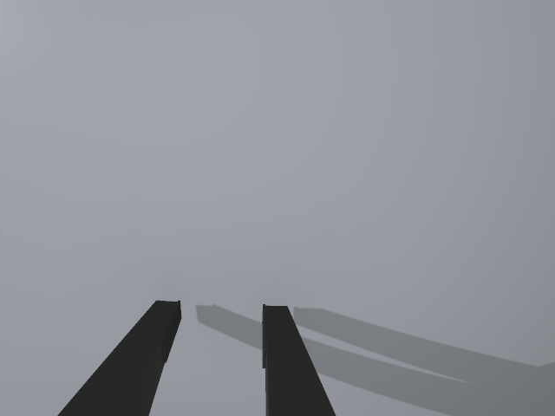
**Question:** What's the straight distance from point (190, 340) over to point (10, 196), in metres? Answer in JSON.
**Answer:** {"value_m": 0.08}

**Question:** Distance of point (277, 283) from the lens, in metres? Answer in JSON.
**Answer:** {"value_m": 0.11}

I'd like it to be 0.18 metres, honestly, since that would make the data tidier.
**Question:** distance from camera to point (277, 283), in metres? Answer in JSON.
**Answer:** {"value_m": 0.11}

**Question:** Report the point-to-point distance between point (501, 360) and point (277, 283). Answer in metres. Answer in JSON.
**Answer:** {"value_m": 0.11}

